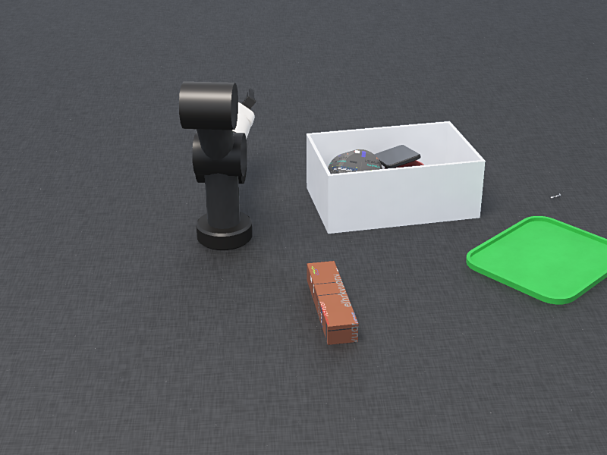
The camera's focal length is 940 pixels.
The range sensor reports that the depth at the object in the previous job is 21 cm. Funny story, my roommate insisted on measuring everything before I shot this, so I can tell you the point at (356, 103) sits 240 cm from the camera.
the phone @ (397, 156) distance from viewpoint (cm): 184
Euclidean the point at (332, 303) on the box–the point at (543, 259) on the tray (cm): 43
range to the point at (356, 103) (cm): 240
